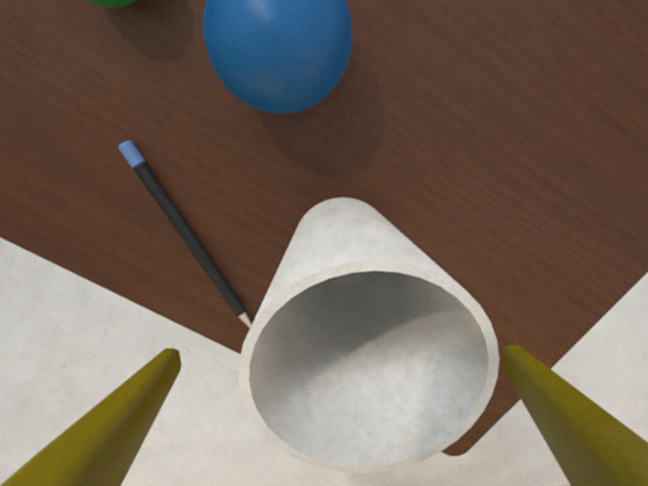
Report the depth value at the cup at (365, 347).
The range from the camera to the cup at (365, 347) is 6.8 inches.
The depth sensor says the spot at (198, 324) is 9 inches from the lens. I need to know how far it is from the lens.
The depth of the spot at (198, 324) is 9 inches.
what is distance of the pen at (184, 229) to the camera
The pen at (184, 229) sits 7.9 inches from the camera.
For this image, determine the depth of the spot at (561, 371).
The camera sees the spot at (561, 371) at a depth of 9.8 inches.
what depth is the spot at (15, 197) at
The z-distance from the camera to the spot at (15, 197) is 7.8 inches.
